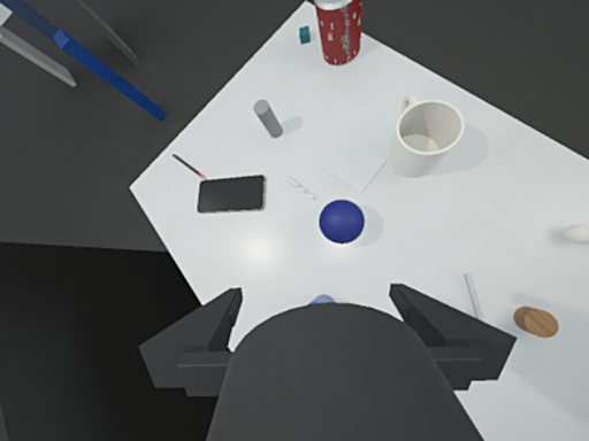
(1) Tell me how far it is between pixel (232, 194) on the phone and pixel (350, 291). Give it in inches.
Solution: Looks like 11.1 inches.
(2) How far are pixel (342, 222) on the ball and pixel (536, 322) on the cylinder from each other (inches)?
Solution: 10.4 inches
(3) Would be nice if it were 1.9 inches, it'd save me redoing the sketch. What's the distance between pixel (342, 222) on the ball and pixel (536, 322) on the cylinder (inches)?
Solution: Close to 10.4 inches.
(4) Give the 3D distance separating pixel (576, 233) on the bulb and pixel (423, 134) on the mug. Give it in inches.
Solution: approx 9 inches
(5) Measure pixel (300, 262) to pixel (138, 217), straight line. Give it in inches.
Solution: 57.9 inches
